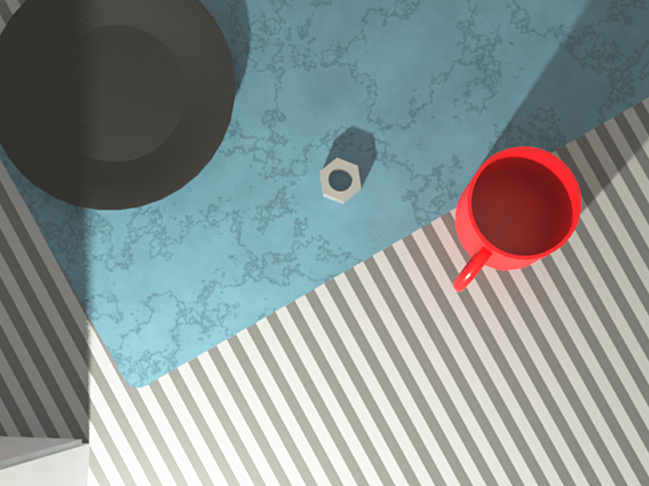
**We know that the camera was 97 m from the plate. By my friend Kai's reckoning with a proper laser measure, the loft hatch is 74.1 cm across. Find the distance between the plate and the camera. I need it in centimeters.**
That 97 m doesn't fit this picture. I'd estimate 97.2 cm.

